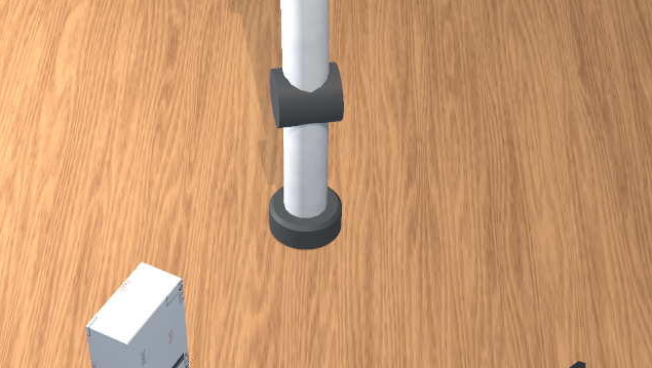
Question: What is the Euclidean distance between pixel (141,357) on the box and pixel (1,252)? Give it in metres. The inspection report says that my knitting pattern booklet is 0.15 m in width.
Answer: 0.3

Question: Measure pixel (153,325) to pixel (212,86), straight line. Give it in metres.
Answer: 0.5

